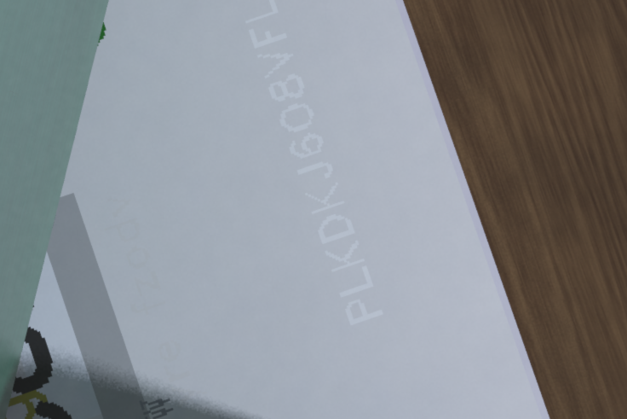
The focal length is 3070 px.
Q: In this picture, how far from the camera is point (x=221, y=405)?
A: 76 centimeters
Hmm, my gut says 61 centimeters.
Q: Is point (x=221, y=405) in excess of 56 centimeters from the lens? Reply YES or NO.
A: YES
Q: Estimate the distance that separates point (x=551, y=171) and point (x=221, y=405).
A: 70 centimeters
